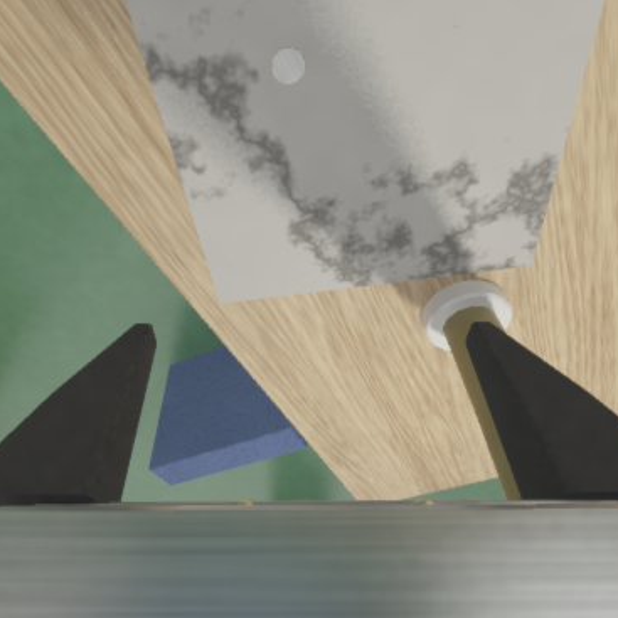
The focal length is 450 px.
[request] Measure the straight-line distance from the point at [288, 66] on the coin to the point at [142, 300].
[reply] 140 cm
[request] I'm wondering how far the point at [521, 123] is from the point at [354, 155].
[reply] 13.6 cm
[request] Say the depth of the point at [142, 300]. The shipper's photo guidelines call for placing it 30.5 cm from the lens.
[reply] 158.6 cm
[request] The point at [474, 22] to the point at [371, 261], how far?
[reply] 21.7 cm
